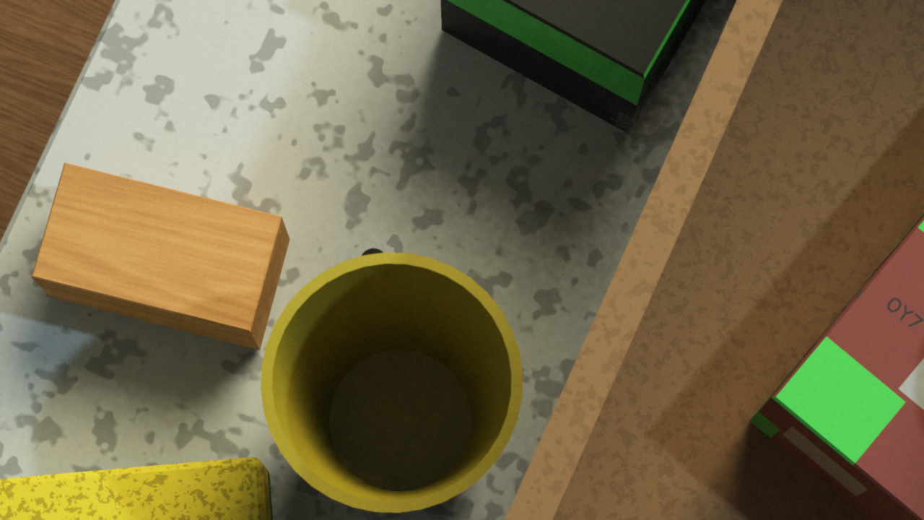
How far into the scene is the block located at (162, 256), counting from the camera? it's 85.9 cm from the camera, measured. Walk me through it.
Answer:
Distance from the camera ≈ 85.9 cm (as stated)
Answer: 85.9 cm
